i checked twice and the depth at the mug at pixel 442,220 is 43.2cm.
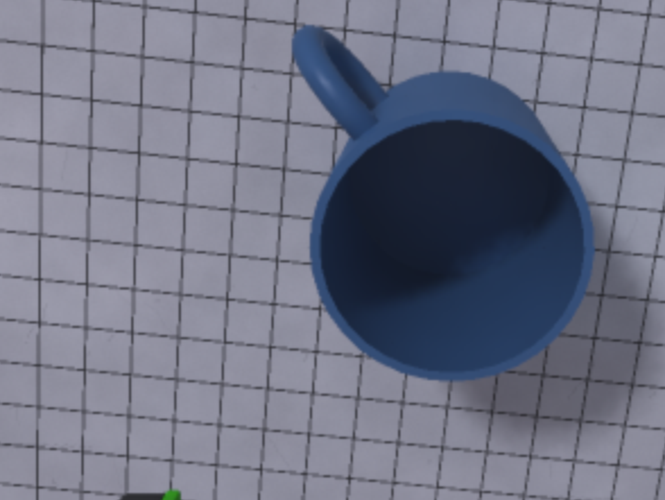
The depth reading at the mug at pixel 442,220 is 43.2cm.
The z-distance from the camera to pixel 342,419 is 47.7cm.
